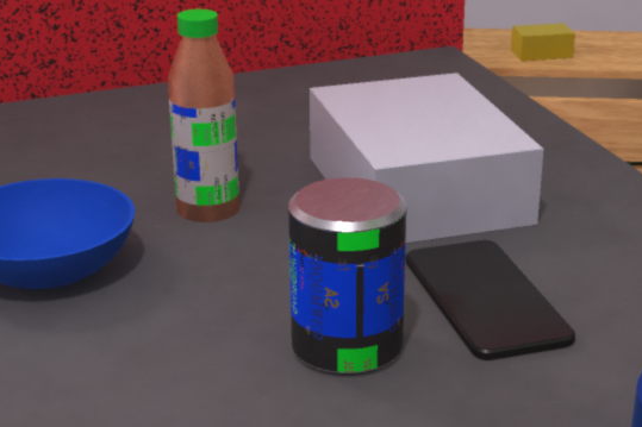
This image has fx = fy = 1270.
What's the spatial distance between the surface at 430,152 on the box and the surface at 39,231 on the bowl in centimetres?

30.5cm.

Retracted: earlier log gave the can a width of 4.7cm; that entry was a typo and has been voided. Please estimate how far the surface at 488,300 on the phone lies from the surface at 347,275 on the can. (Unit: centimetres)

14.9cm.

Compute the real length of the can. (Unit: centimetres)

12.6cm.

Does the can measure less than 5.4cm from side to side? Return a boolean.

False

